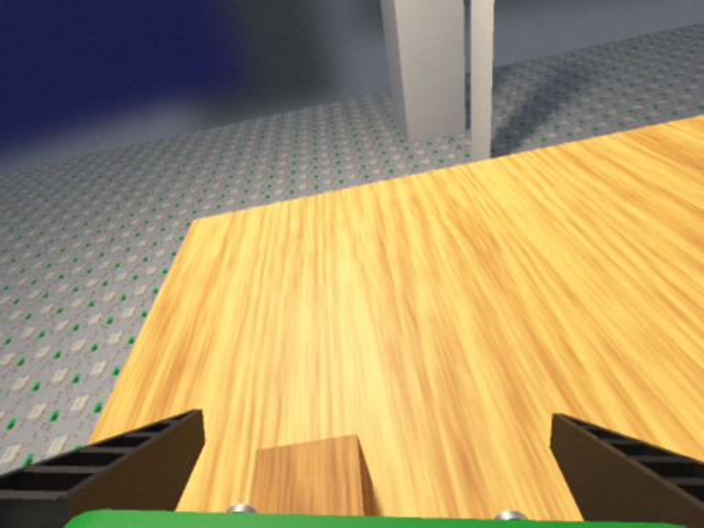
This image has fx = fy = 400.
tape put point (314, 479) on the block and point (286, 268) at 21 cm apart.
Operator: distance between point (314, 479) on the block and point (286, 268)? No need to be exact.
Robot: 21 cm
